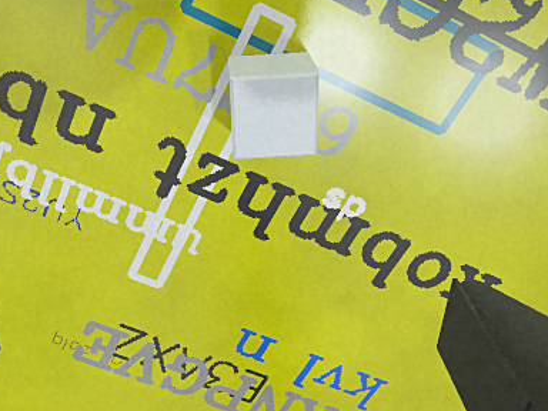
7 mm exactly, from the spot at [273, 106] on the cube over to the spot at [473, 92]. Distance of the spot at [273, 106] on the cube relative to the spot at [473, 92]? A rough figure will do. Roughly 7cm. The 7 mm figure must have the wrong number or unit.
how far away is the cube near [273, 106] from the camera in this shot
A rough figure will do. 18cm
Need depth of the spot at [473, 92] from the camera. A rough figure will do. 21cm
